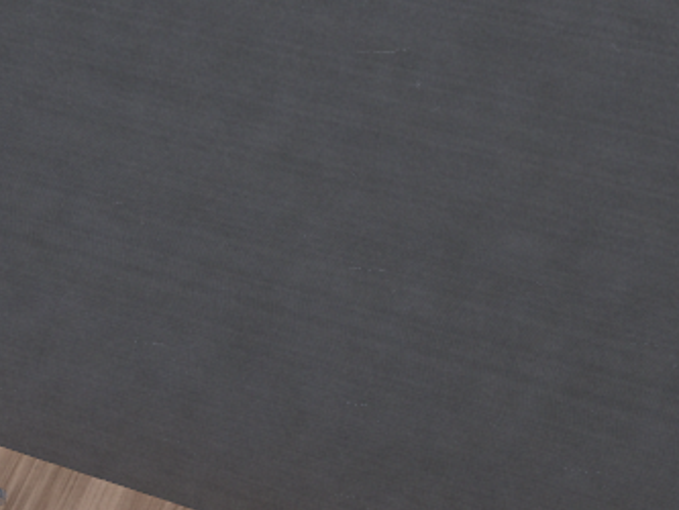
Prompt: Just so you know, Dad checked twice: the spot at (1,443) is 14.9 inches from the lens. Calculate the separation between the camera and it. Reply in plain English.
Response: That's given as 14.9 inches.

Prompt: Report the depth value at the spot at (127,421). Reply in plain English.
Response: 12.6 inches from the camera.

